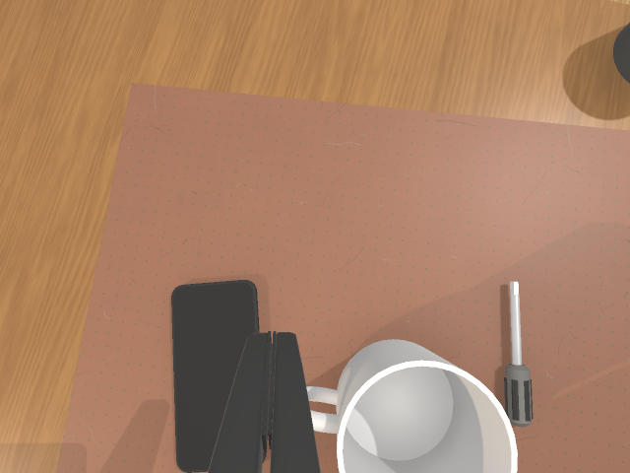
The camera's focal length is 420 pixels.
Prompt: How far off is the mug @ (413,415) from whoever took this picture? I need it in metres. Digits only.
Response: 0.321

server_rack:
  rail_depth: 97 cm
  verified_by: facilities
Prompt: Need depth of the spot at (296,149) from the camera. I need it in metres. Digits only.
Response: 0.359

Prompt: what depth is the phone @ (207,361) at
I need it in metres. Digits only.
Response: 0.329

